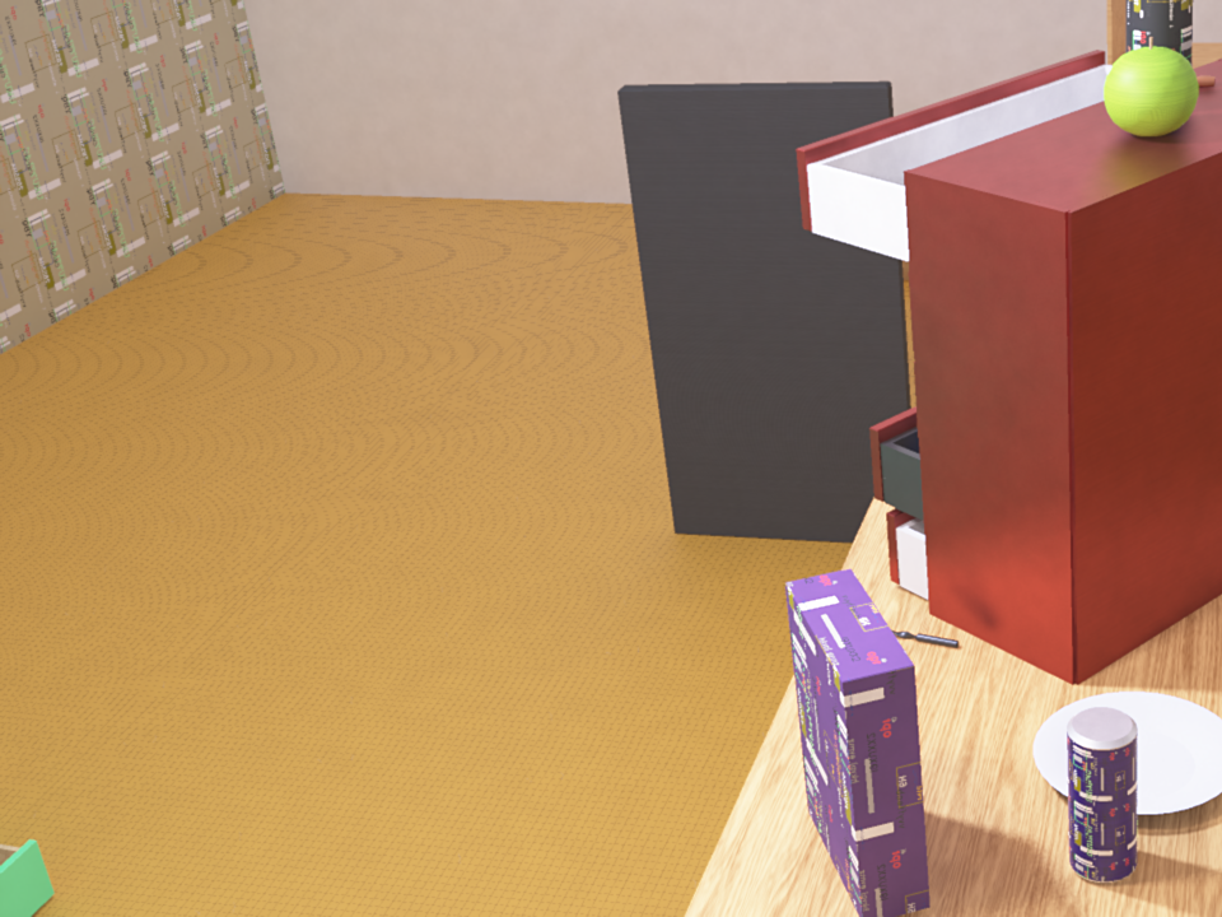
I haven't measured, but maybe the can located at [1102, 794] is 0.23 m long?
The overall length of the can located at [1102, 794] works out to 0.14 m.
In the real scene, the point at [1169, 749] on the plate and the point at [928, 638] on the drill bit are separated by 0.28 m, point to point.
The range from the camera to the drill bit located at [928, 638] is 1.7 m.
